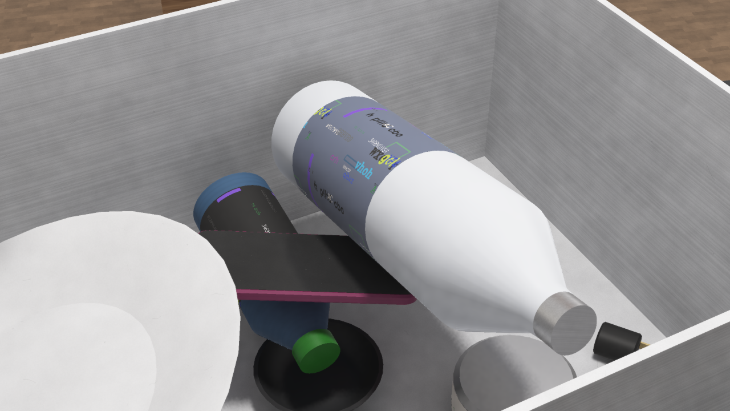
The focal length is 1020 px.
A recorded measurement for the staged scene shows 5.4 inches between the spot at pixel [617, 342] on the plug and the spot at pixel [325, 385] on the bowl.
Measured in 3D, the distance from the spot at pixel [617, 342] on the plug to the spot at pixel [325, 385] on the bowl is 5.4 inches.
